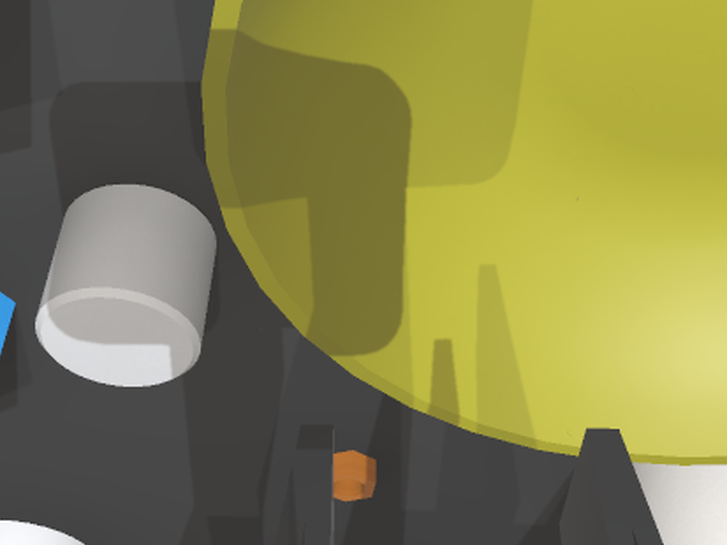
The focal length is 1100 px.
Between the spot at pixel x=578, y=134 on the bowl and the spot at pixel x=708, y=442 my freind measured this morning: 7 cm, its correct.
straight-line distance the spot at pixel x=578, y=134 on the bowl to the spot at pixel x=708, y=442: 7 cm
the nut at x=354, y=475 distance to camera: 31 cm
